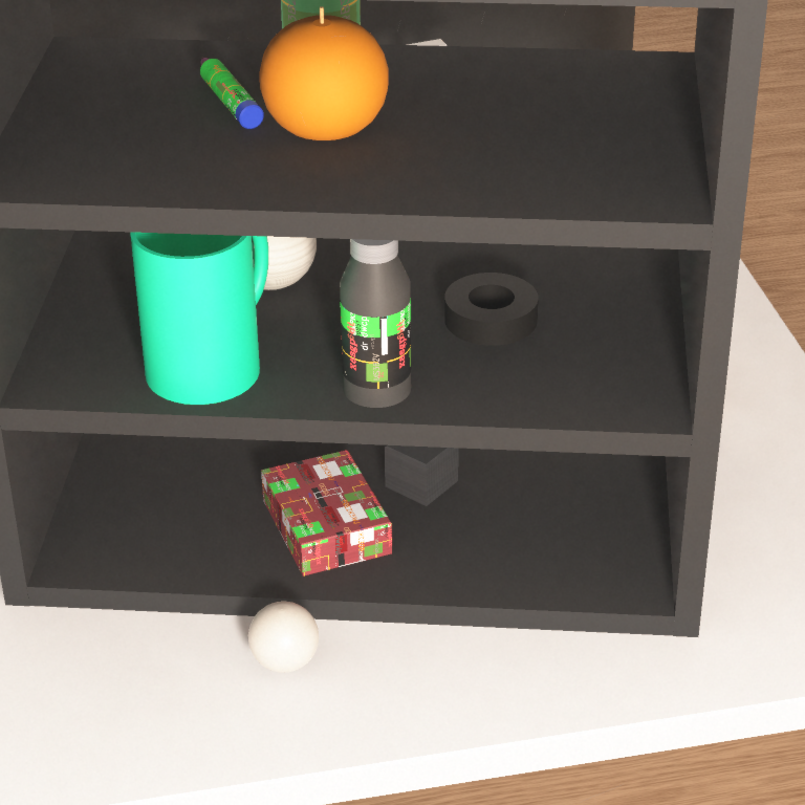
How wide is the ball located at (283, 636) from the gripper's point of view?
My estimate is 0.05m.

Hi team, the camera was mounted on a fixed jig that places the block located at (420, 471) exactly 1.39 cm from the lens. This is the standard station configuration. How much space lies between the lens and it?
I think there's been a mix-up: it looks like 1.39m, not 1.39 cm.

